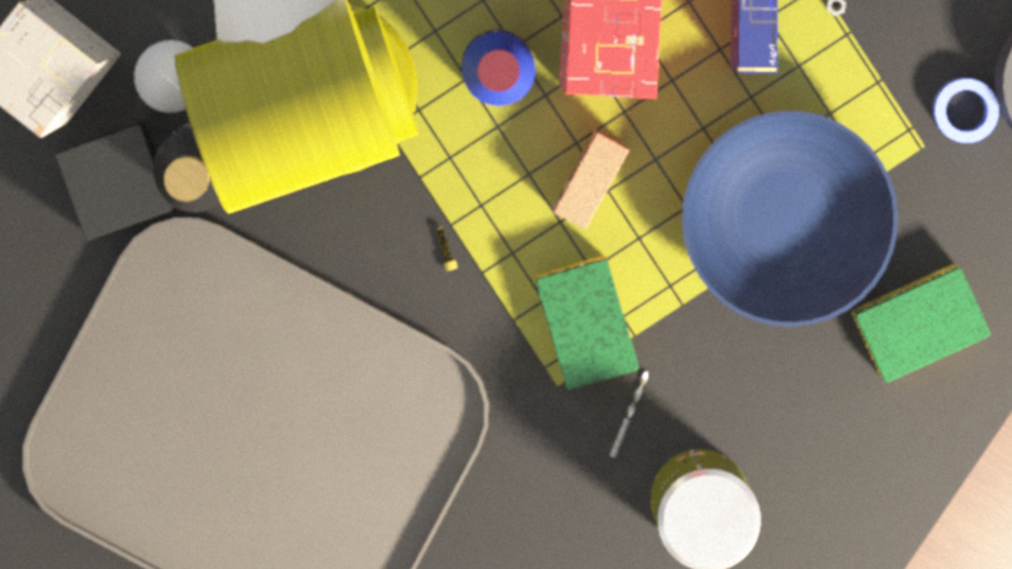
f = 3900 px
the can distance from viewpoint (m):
2.81
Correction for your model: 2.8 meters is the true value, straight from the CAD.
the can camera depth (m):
2.8
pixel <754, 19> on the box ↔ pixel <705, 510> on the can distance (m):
0.36
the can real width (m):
0.07
